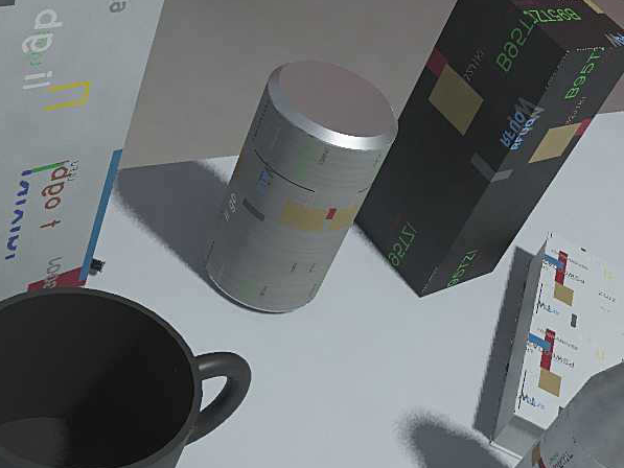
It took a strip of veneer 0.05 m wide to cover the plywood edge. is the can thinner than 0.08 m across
Yes.
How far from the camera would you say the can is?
About 0.44 m.
